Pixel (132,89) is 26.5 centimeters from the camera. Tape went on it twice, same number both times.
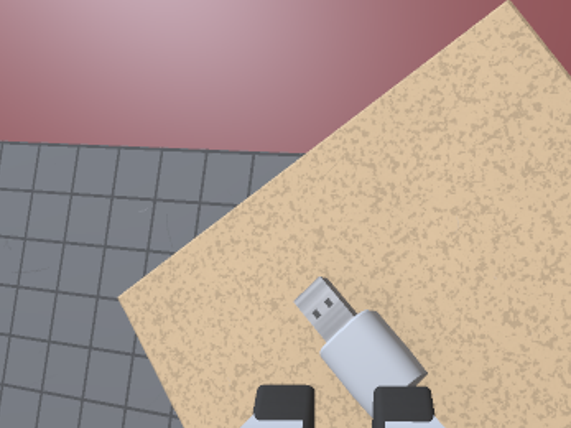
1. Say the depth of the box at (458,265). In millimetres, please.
About 140 mm
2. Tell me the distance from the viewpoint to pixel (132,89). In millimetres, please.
265 mm
